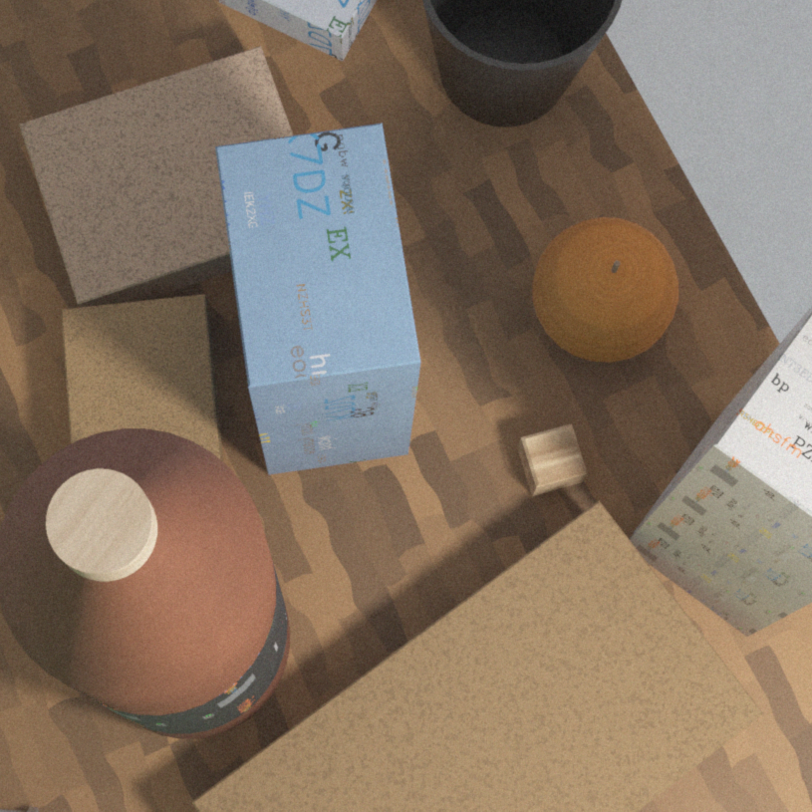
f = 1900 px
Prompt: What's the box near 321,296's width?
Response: 6.3 centimetres.

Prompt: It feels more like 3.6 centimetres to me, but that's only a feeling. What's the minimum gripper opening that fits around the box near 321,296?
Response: 6.3 centimetres.

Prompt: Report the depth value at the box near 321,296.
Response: 70 centimetres.

